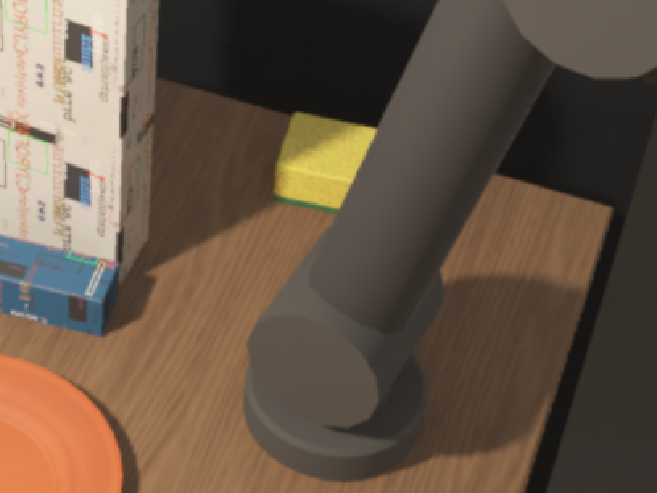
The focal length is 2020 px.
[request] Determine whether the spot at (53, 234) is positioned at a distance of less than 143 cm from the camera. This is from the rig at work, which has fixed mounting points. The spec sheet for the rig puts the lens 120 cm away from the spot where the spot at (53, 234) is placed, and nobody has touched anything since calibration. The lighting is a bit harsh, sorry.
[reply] yes
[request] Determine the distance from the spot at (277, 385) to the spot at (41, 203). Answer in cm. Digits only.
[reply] 19
